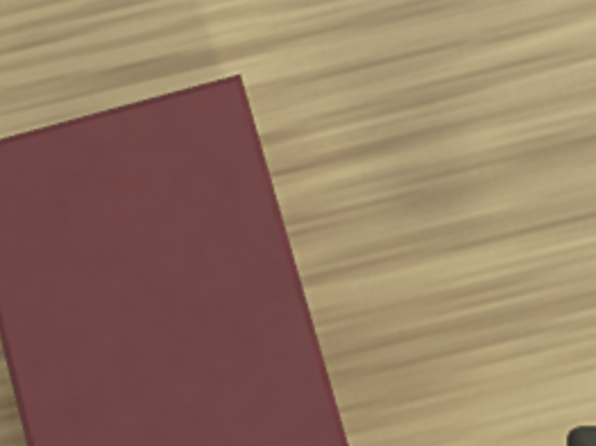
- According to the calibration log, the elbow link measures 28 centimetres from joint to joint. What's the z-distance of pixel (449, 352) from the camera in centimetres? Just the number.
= 19.2
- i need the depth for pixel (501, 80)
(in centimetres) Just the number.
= 19.7
